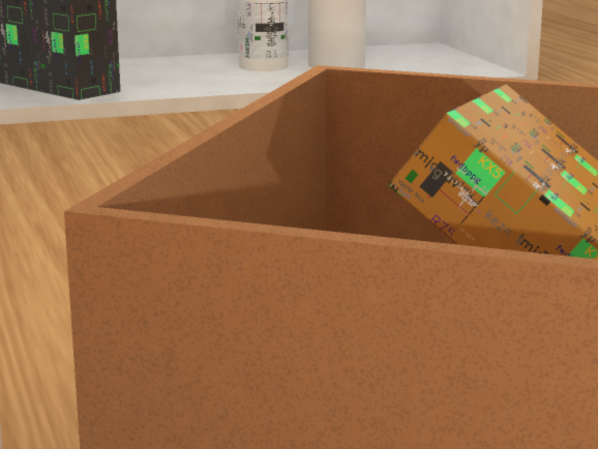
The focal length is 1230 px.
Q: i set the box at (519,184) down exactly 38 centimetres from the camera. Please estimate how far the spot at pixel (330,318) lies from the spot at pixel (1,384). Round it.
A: 27 centimetres
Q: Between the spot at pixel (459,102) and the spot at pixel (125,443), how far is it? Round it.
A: 25 centimetres
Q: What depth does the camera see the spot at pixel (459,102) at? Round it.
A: 55 centimetres
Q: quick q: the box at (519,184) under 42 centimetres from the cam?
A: yes
